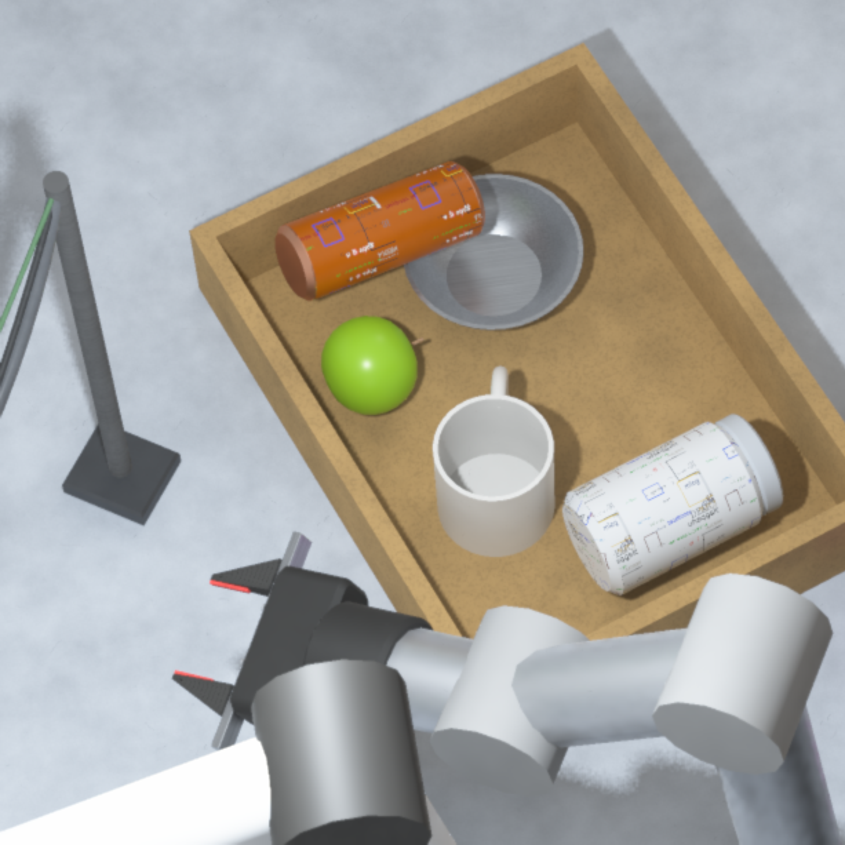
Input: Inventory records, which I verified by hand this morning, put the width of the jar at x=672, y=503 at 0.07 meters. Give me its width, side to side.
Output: 0.07 meters
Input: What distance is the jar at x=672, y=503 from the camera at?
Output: 2.43 meters
